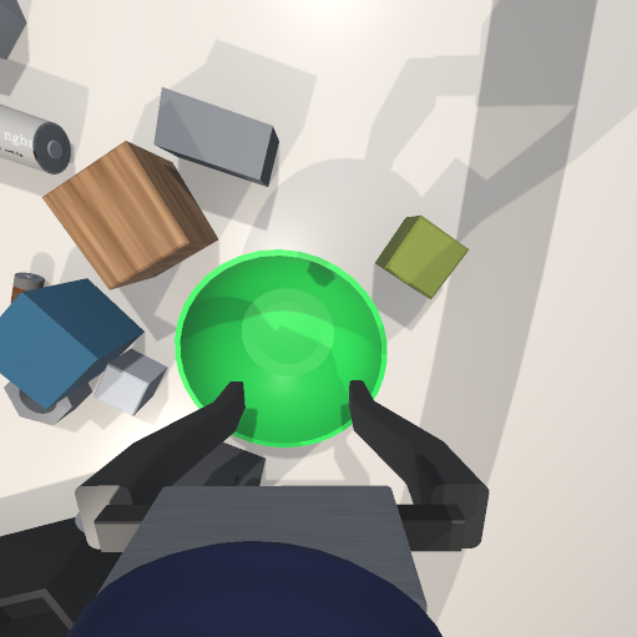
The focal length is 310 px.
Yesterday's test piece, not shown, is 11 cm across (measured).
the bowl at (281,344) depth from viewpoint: 21 cm
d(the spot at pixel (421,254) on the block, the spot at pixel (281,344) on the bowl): 10 cm
